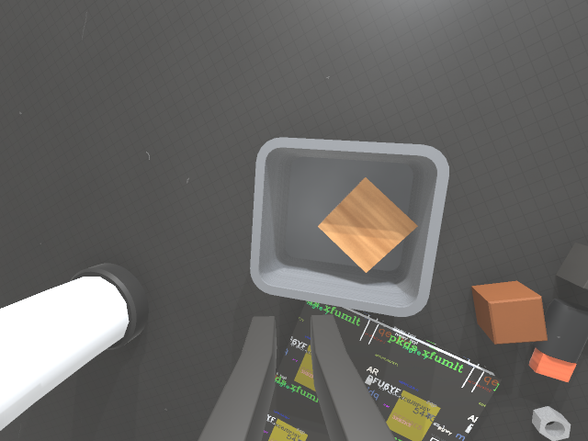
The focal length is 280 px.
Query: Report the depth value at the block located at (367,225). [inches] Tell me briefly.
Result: 7.3 in or so.
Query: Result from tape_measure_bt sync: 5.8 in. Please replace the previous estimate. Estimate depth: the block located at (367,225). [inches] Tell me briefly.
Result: 5.8 in, going by the figure you gave.
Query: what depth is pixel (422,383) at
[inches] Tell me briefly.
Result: 7.2 in.
